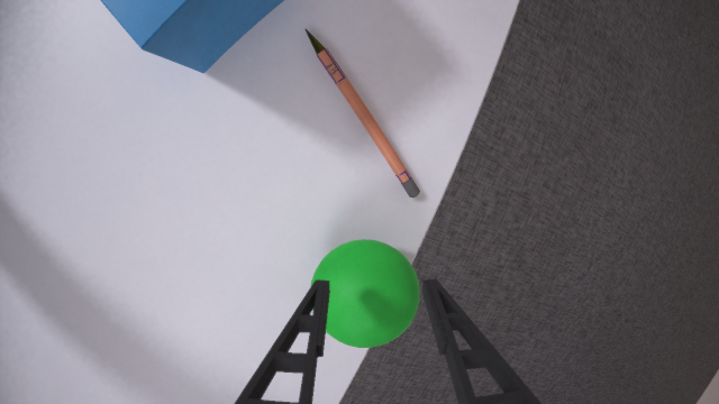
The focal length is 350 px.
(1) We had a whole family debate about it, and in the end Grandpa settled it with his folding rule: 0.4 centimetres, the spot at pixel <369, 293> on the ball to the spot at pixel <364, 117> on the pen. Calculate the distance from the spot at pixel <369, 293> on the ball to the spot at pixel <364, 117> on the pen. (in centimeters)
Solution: That 0.4 centimetres doesn't fit this picture. I'd estimate 10.4 centimetres.
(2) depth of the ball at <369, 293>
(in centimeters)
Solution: Around 17.5 centimetres
